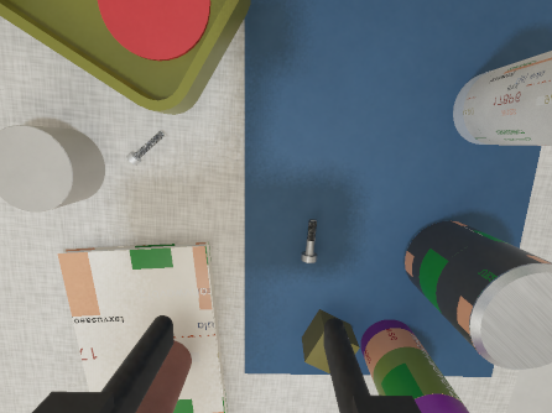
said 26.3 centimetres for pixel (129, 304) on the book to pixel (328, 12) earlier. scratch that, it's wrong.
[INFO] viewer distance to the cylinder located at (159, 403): 23.4 centimetres
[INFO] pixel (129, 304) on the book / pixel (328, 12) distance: 30.9 centimetres
